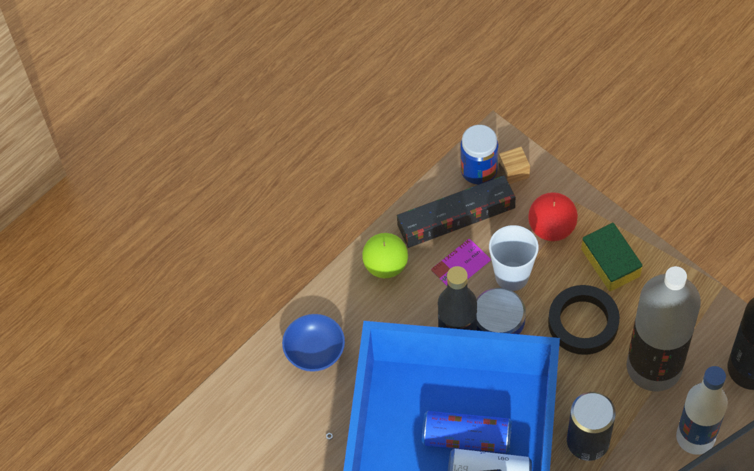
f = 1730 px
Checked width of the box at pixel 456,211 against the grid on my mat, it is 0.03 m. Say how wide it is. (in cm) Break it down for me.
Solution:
Real size ≈ 3.0 cm, as given
There's nothing to calculate: the width is 3.0 cm.
